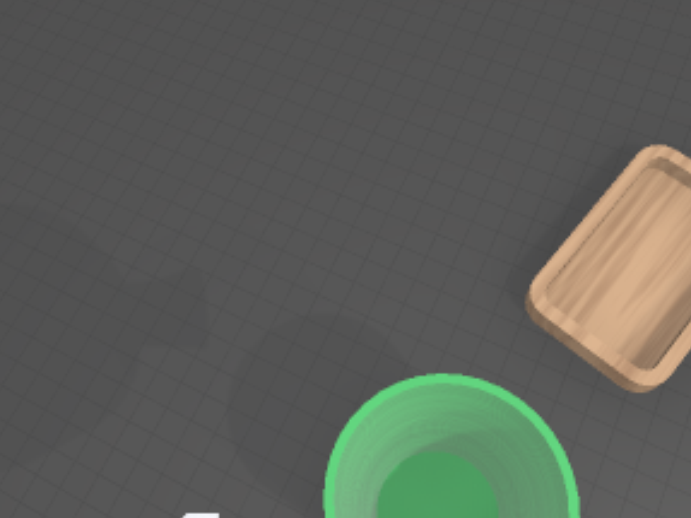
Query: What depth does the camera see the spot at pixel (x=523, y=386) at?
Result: 32.8 centimetres.
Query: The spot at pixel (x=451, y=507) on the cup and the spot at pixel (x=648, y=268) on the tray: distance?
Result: 13.1 centimetres.
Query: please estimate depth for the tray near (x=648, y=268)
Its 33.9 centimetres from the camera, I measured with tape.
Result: 33.9 centimetres.
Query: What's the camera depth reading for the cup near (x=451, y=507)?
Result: 30.9 centimetres.
